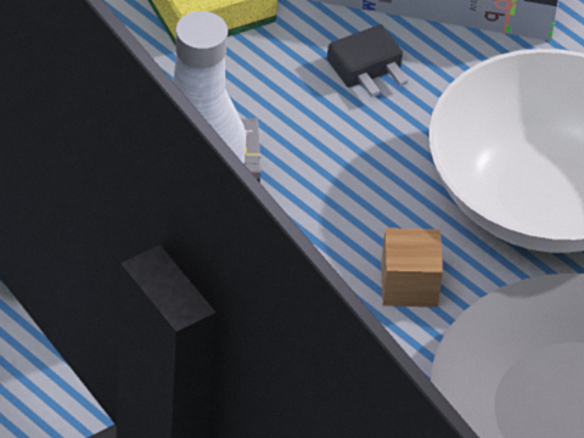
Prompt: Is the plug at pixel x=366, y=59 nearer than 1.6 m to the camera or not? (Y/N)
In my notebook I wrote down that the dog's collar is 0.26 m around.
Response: N

